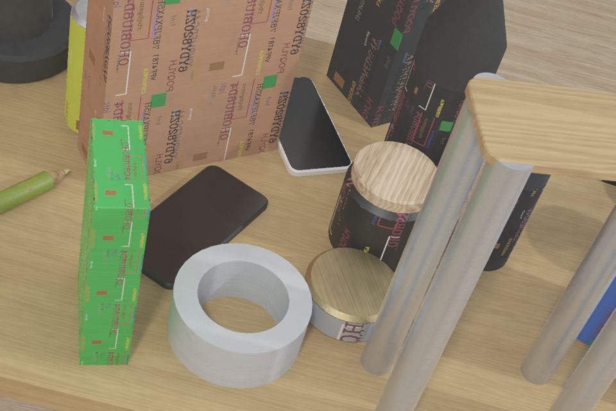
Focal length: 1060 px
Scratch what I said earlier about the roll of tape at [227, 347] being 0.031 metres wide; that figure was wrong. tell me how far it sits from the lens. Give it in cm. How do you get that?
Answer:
Actual size ≈ 11.0 cm
Endpoints: (172, 294), (303, 337)
Apparent size = √((303 − 172)² + (337 − 294)²) = 138 px
Distance = focal length × actual size / apparent size = 1060 × 11.0 / 138 = 84.5 cm
